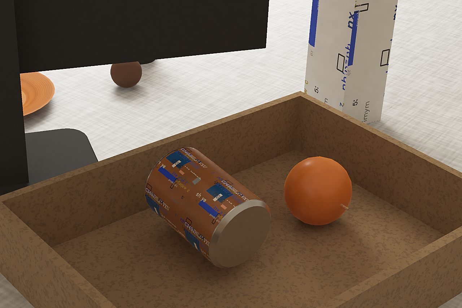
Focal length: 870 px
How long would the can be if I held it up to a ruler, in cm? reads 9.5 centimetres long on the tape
9.5
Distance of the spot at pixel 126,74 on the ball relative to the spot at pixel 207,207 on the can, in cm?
31.5
